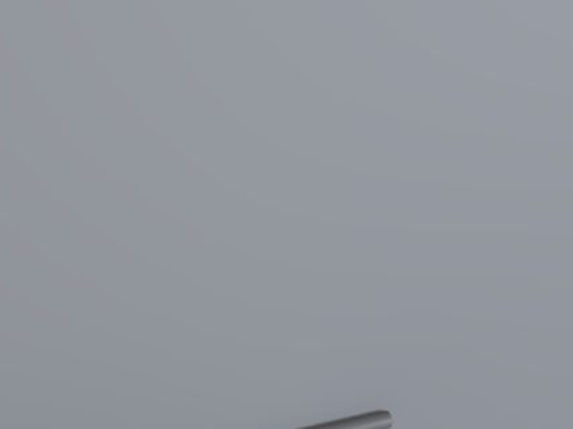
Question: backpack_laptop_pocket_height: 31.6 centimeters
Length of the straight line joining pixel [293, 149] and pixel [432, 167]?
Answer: 2.9 centimeters

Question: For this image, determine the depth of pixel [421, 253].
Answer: Close to 11.4 centimeters.

